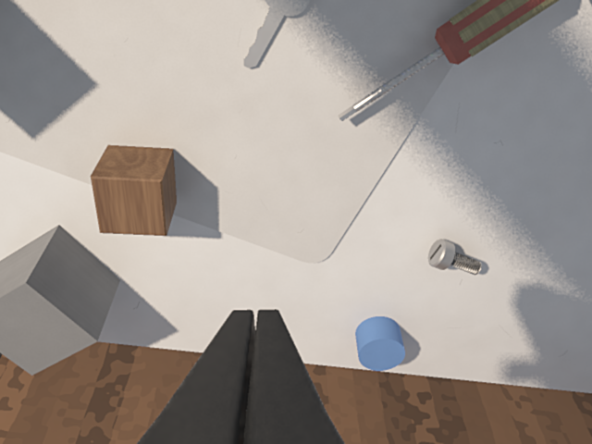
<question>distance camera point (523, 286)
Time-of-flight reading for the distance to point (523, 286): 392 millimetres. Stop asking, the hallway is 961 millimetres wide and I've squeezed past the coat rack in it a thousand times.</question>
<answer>392 millimetres</answer>
